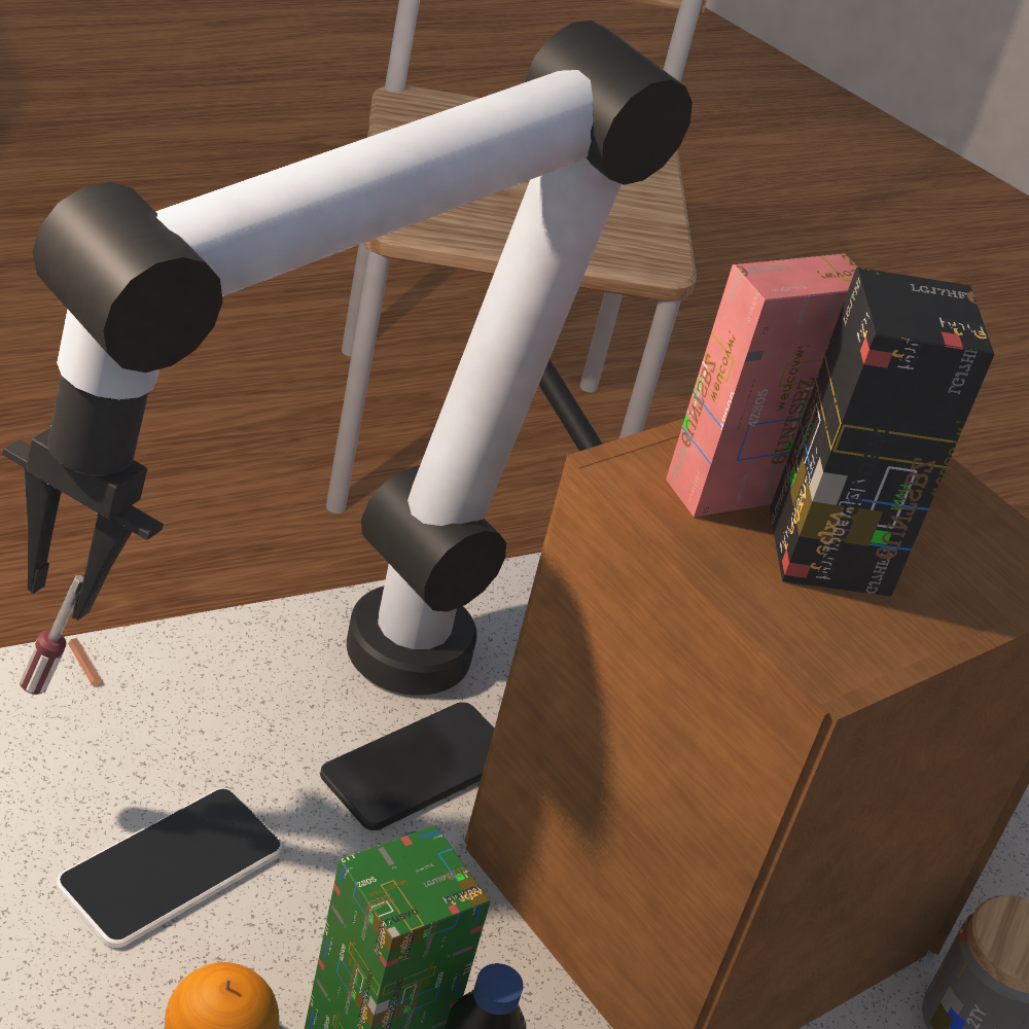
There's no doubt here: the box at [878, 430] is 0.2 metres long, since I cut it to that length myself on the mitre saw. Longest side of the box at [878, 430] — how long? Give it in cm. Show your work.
Real span = 20.0 cm (as stated)
No estimate is needed, so the answer is 20.0 cm.
